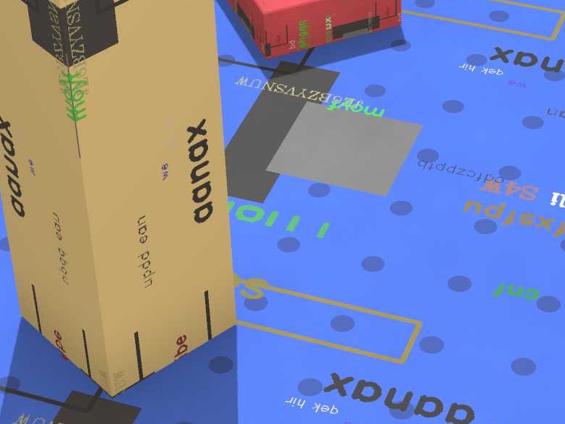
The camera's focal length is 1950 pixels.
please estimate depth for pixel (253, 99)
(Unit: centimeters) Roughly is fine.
97 cm.
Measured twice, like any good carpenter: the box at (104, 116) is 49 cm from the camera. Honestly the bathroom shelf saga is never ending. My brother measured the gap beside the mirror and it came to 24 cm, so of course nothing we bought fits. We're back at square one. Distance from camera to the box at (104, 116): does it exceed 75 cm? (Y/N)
N.
